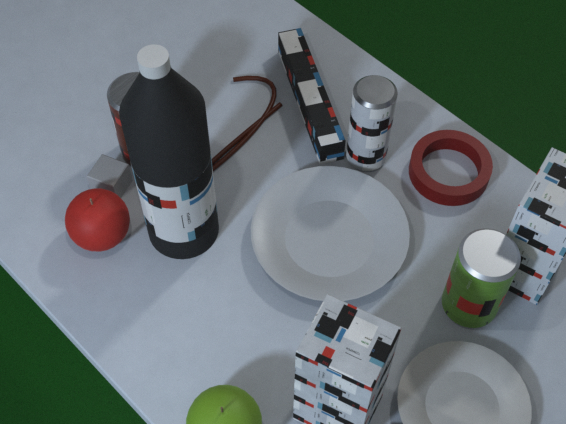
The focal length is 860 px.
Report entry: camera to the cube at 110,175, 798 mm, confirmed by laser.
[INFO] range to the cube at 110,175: 798 mm
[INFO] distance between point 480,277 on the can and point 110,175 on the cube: 350 mm
